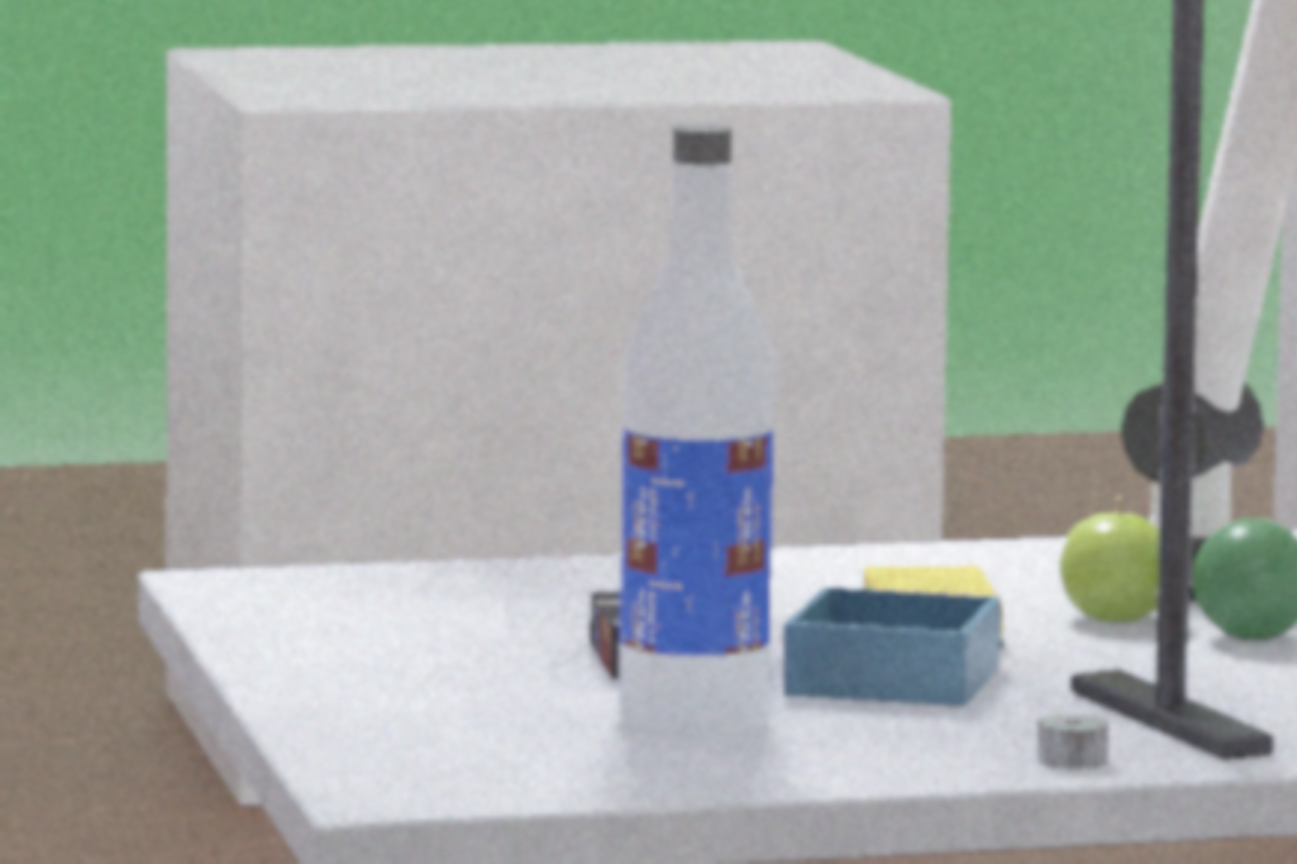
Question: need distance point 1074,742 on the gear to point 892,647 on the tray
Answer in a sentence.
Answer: My estimate is 0.17 m.

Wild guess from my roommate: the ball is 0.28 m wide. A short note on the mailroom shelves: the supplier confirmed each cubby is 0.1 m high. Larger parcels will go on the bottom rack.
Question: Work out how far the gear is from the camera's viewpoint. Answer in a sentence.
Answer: I'd say 2.85 m.

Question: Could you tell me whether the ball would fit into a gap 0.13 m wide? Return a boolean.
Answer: True

